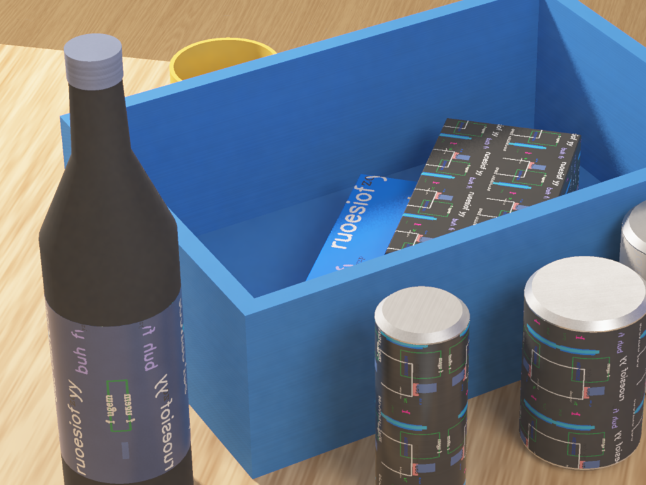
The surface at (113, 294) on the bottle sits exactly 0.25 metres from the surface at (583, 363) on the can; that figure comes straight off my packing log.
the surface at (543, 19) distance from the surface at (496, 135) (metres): 0.1
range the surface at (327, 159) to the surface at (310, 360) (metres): 0.26
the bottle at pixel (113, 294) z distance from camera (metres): 1.08
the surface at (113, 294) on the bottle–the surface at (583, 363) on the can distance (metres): 0.25
